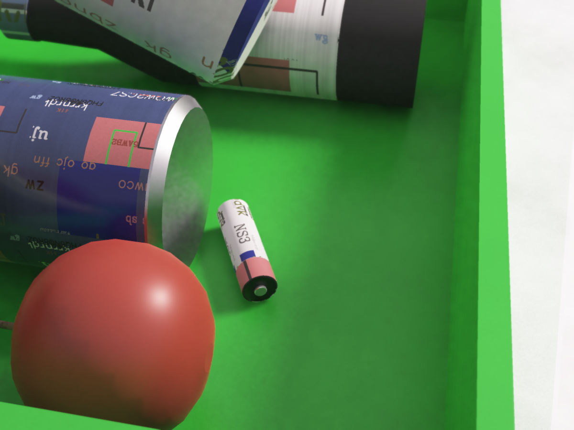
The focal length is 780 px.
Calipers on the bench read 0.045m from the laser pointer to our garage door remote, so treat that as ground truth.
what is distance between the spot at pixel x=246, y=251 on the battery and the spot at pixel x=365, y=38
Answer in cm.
13.6 centimetres.
